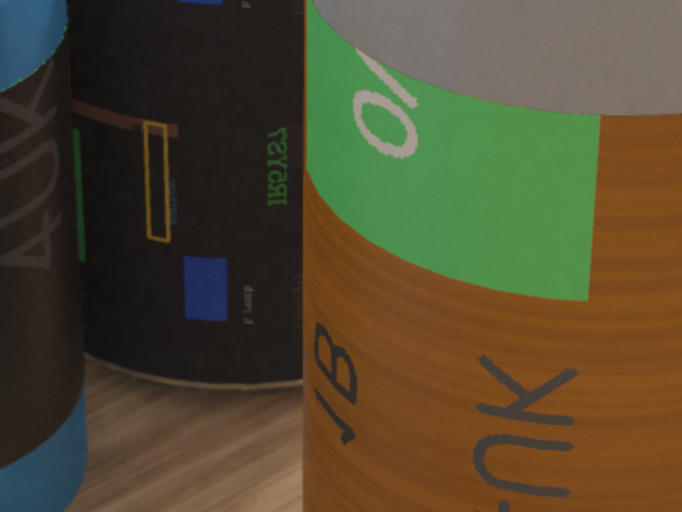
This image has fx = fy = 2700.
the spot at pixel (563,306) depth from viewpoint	29.9 cm
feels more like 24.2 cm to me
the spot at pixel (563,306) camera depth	29.9 cm
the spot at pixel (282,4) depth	37.7 cm
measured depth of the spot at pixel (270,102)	38.5 cm
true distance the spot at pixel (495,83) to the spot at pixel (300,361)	13 cm
